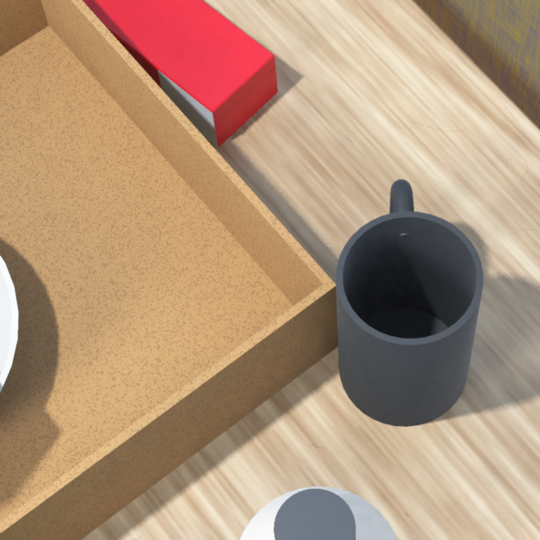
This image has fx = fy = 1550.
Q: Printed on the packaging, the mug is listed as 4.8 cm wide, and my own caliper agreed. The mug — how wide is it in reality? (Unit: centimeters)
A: 4.8 cm
